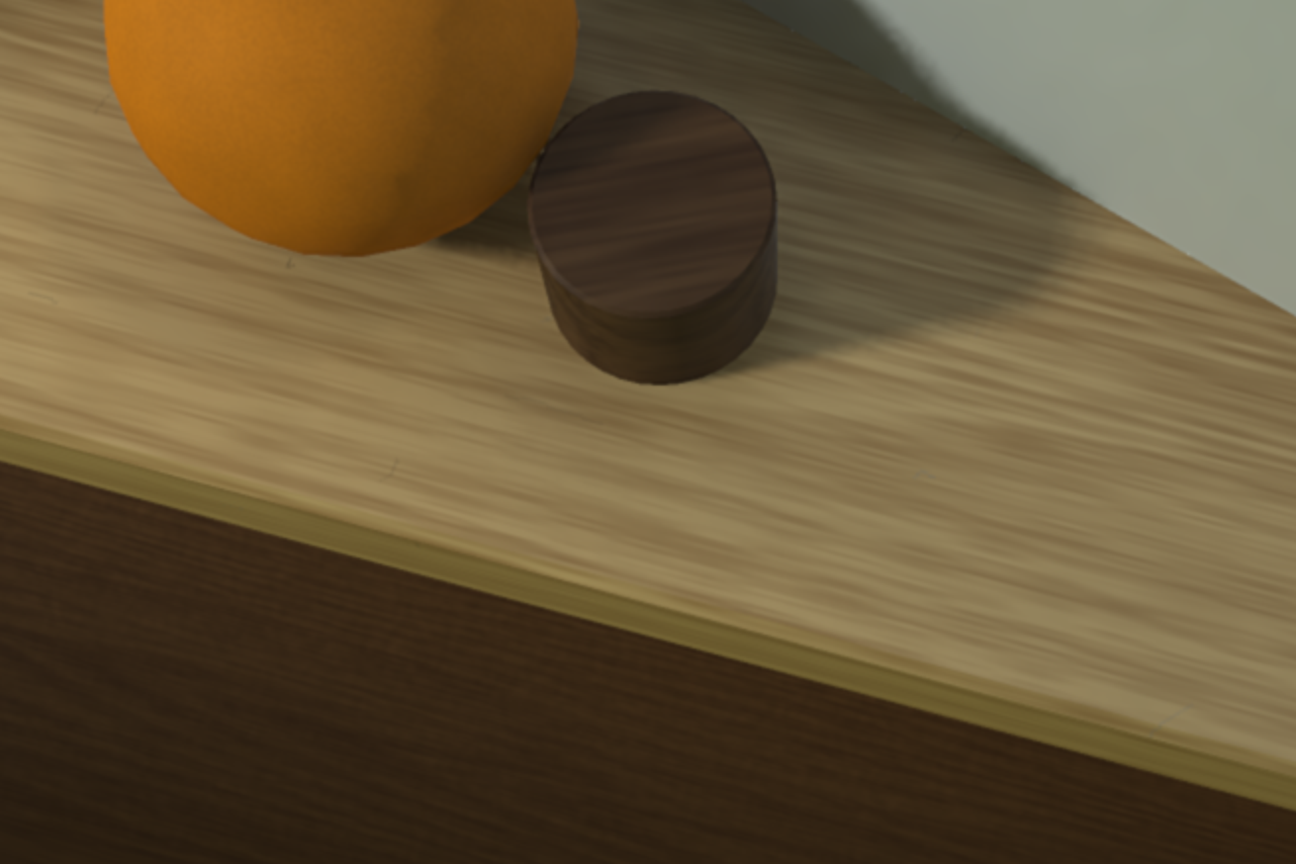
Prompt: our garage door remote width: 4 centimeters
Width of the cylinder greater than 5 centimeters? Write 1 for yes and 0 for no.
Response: 0

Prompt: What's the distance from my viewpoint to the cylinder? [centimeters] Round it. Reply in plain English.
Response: The camera is 37 centimeters from the cylinder.

